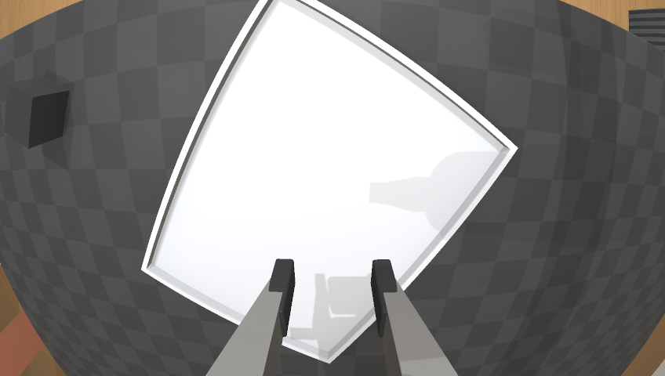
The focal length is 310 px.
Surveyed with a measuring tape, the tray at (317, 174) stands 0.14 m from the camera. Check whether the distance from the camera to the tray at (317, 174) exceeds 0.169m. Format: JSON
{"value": false}
